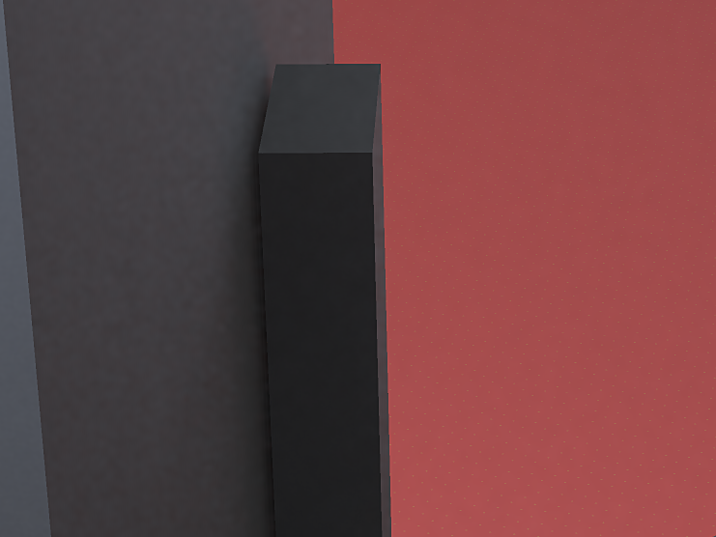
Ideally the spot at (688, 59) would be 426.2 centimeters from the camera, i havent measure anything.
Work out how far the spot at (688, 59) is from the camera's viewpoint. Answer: 339.9 centimeters
